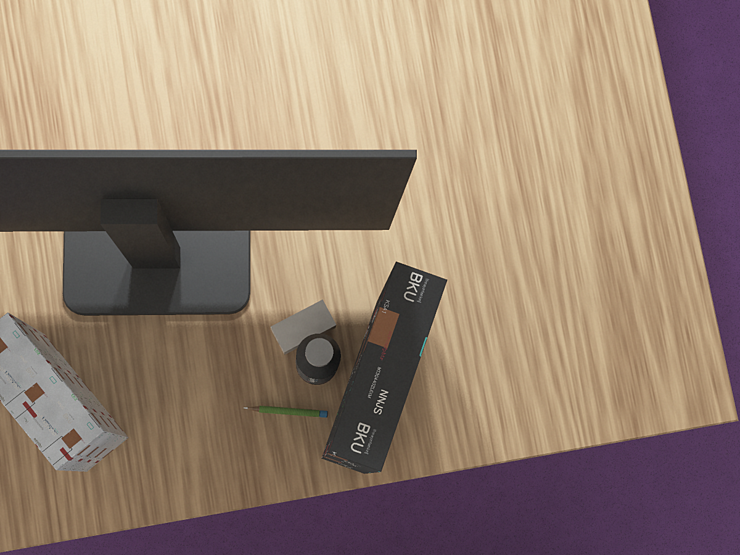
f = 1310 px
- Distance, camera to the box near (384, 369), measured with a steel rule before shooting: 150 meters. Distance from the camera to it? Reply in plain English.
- 150 meters can't be right. It looks like about 1.26 meters.
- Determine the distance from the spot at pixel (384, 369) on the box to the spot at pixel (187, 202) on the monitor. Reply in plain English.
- I get 0.26 meters.
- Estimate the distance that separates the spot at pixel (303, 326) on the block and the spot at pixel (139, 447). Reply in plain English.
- Roughly 0.24 meters.
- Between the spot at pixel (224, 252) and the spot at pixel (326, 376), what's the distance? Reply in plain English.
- They're about 0.22 meters apart.
